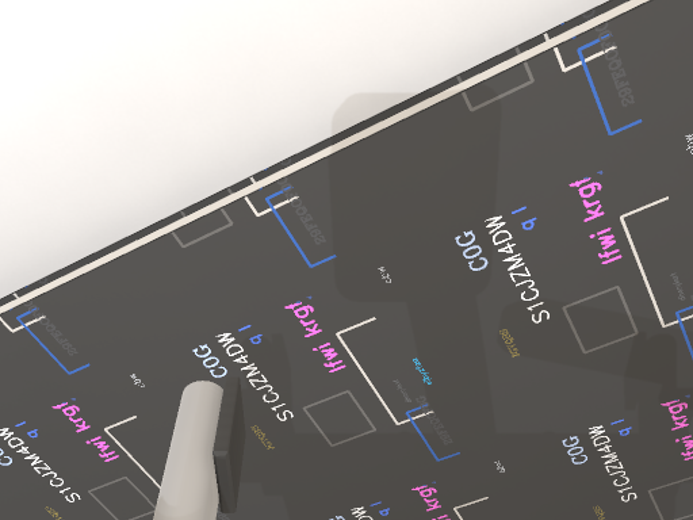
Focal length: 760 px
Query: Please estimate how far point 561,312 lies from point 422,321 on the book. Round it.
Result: approximately 3 cm
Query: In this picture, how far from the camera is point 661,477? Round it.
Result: approximately 20 cm
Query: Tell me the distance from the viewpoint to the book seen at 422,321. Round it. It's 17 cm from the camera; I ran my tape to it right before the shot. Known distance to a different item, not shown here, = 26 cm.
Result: 17 cm
